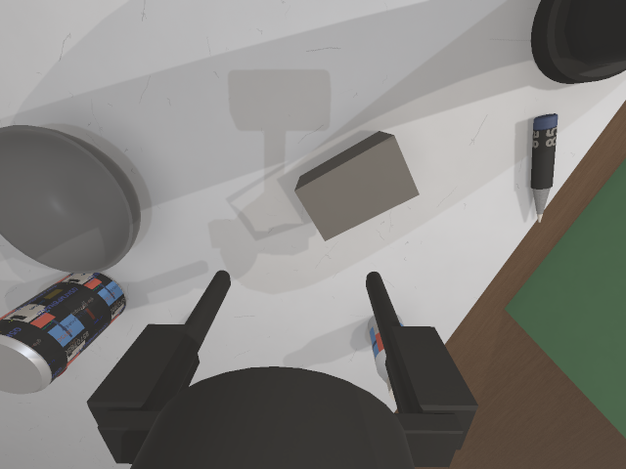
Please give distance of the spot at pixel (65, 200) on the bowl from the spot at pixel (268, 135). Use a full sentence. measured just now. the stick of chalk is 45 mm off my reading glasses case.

The Euclidean distance from the spot at pixel (65, 200) on the bowl to the spot at pixel (268, 135) measures 228 mm.

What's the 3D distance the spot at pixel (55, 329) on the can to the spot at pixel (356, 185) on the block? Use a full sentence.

The 3D distance between the spot at pixel (55, 329) on the can and the spot at pixel (356, 185) on the block comes to 307 mm.

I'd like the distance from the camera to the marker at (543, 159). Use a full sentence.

The camera is separated from the marker at (543, 159) by 238 mm.

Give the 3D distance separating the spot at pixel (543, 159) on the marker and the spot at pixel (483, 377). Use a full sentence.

The straight-line distance between the spot at pixel (543, 159) on the marker and the spot at pixel (483, 377) is 1757 mm.

